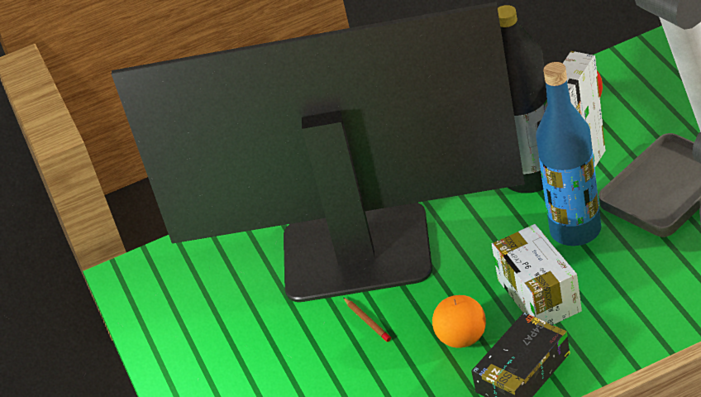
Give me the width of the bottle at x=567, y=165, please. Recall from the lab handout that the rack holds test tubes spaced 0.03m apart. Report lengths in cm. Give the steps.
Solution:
Distance from the camera ≈ 235.5 cm
Opposite edges: (539, 157), (592, 150)
Span in pixels = √((592 - 539)² + (157 - 150)²) = 53 px
Focal length ≈ 1680 px
Physical span = distance from the camera · span in pixels / focal length = 235.5 · 53 / 1680 = 7.4 cm
